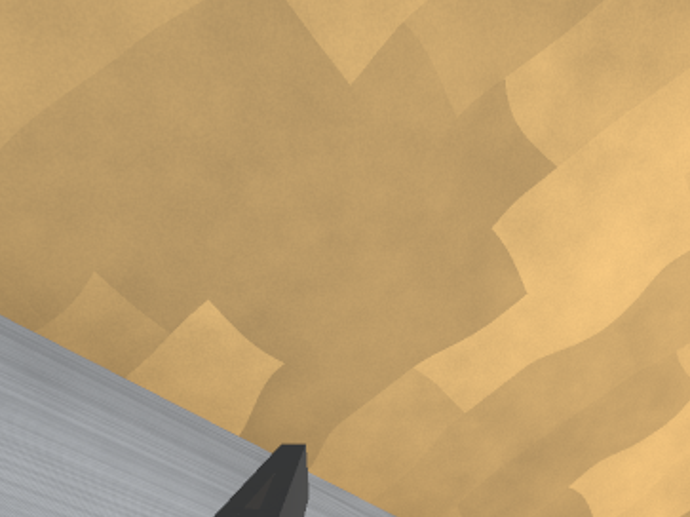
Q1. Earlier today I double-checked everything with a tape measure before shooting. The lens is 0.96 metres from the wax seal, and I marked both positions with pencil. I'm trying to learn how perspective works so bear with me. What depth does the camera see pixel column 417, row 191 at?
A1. Roughly 0.183 metres.

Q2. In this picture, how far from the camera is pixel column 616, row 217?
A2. Roughly 0.2 metres.

